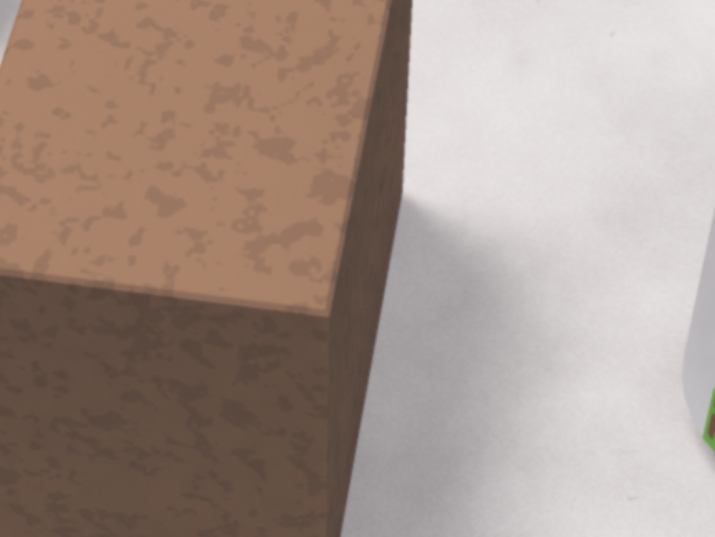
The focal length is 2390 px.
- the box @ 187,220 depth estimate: 39 cm.
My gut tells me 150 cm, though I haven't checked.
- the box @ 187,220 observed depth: 39 cm.
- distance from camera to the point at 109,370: 39.9 cm.
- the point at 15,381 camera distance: 40.5 cm.
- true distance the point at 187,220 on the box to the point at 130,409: 3.8 cm.
